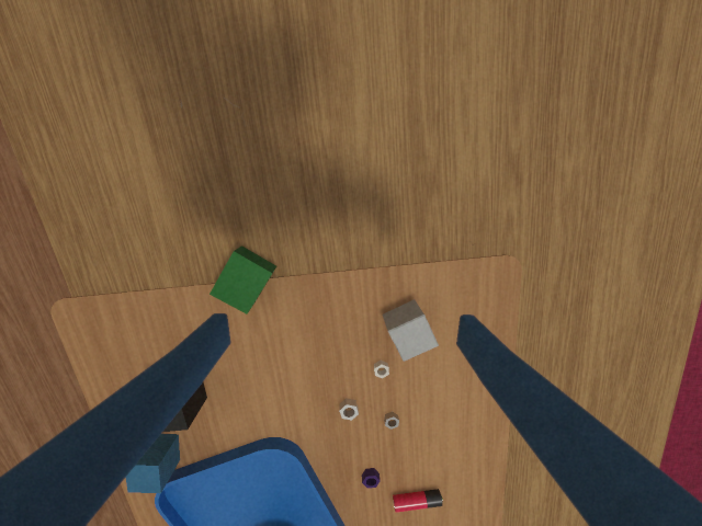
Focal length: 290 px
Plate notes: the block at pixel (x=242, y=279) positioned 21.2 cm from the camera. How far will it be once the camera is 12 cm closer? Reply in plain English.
That would be 9.2 cm.
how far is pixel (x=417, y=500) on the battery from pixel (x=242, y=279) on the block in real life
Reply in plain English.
I get 28.5 cm.
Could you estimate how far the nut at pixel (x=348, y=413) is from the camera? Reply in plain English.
26.7 cm from the camera.
